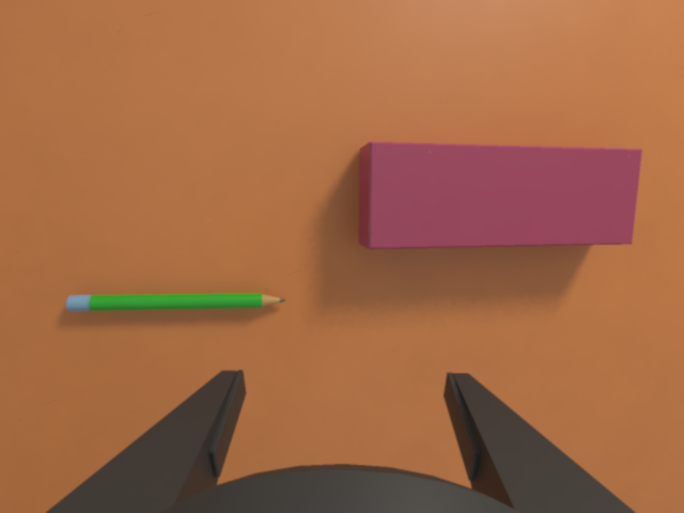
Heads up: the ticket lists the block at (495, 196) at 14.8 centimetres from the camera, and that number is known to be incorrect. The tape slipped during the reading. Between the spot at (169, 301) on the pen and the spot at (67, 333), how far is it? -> Straight line: 6.2 centimetres.
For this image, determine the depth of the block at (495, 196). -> Maybe 21.7 centimetres.
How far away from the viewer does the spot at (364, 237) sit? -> 22 centimetres or so.
